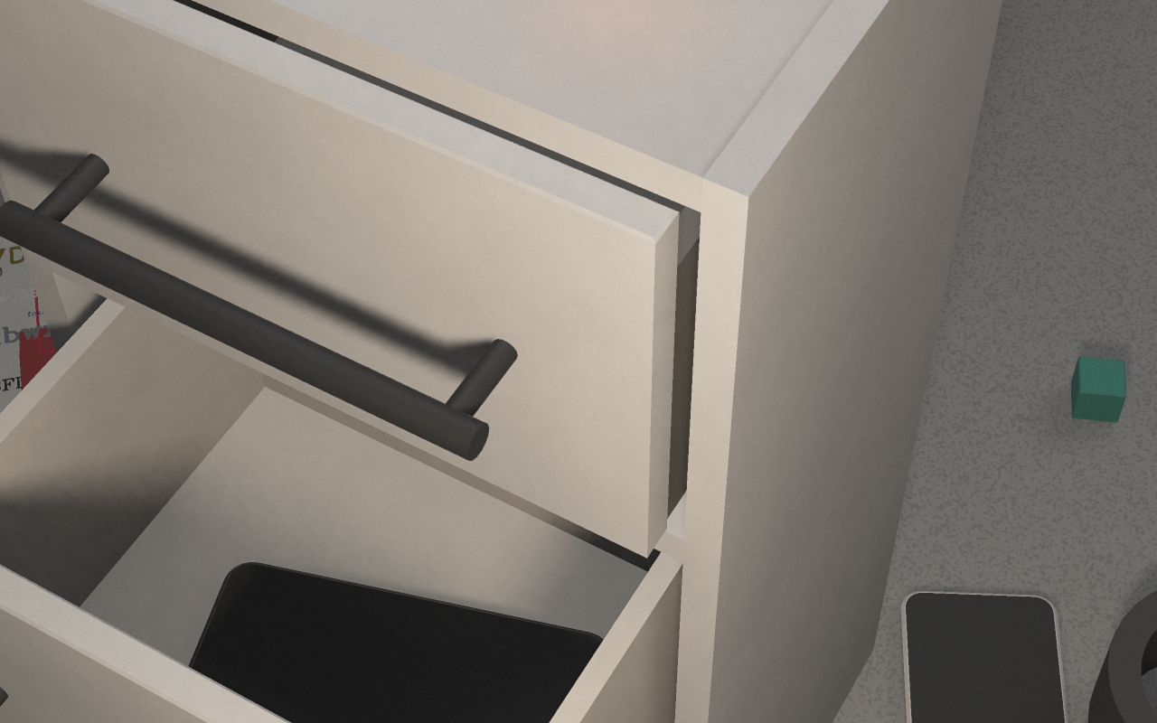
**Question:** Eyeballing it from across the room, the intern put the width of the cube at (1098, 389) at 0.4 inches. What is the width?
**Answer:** I'd estimate 1 inch.

